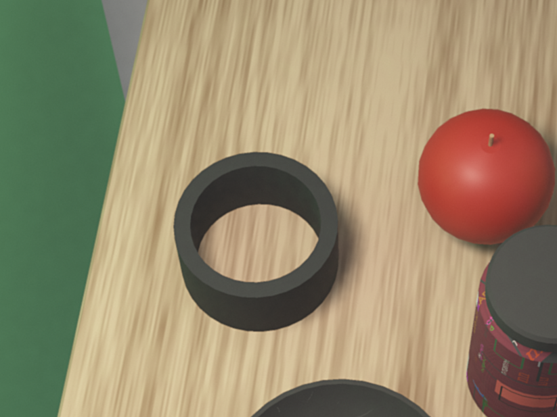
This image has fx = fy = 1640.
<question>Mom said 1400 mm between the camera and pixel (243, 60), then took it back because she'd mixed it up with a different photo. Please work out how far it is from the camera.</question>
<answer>1060 mm</answer>
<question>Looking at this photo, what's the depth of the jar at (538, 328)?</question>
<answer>822 mm</answer>
